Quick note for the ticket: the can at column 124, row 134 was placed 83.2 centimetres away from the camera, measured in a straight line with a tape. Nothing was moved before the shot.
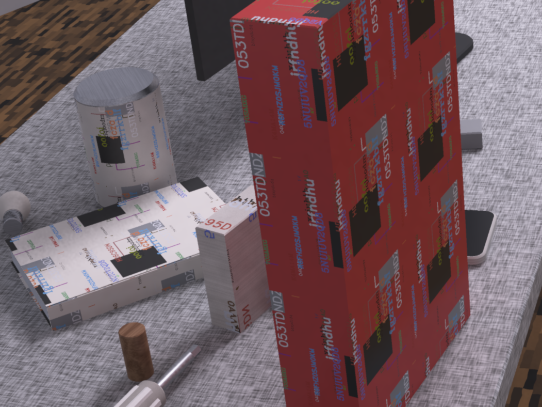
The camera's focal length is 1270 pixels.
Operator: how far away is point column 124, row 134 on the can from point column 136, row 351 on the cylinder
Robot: About 19.2 centimetres
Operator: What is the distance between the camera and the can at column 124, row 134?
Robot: 83.2 centimetres
